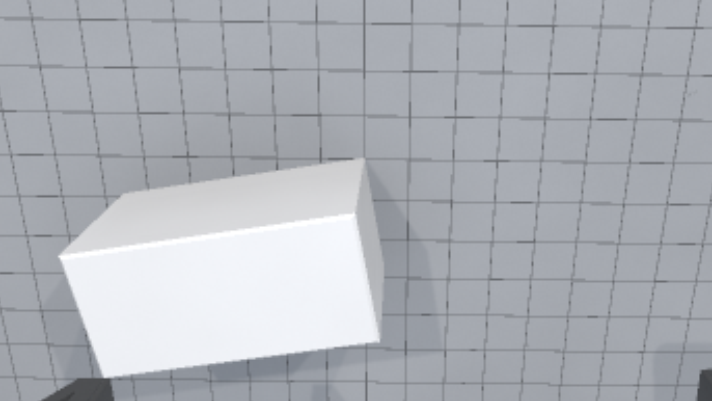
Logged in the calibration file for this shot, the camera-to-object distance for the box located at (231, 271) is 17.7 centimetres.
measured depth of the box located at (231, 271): 17.7 centimetres.
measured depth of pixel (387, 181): 21.4 centimetres.
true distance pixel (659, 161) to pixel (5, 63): 19.1 centimetres.
